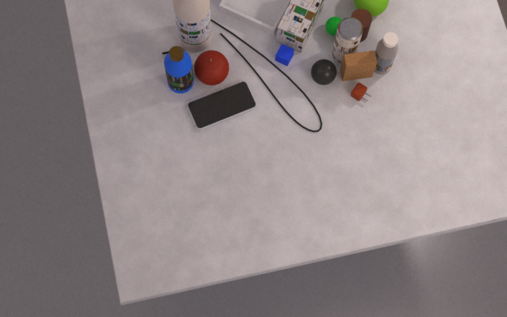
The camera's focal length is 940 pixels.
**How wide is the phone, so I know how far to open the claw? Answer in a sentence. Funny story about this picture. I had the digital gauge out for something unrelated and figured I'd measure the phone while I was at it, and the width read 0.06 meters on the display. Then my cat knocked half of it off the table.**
The true width of the phone is 0.06 meters.

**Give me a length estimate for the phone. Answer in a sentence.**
The true length of the phone, not its pixel size, is 0.12 meters.

